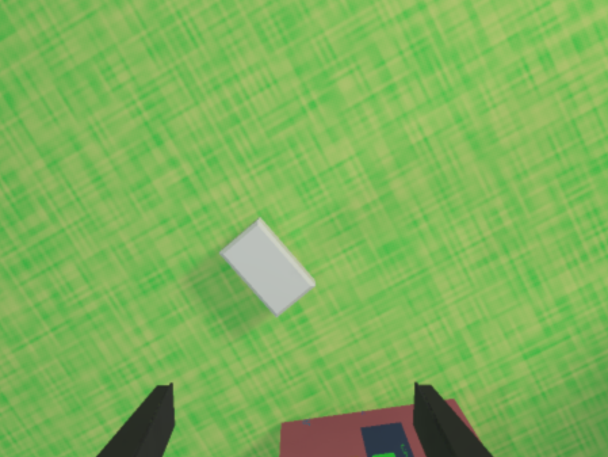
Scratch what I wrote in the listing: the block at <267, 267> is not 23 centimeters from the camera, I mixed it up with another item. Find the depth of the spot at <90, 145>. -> about 20.7 centimeters
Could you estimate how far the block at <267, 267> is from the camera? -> about 20.5 centimeters
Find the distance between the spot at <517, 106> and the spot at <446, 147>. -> about 3.3 centimeters
